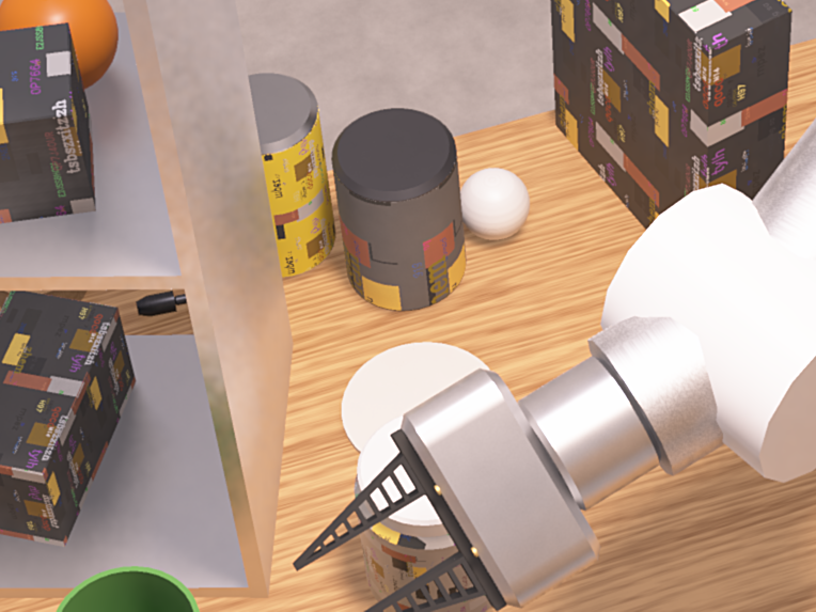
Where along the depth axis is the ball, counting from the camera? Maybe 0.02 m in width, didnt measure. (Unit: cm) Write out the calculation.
Real size: about 4.1 cm
Edges: (461, 206), (528, 200)
Size in pixels = sqrt((528 - 461)^2 + (206 - 200)^2) = 67 px
Focal length: about 2650 px
Depth = focal length * real size / size in pixels = 2650 * 4.1 / 67 = 162.2 cm
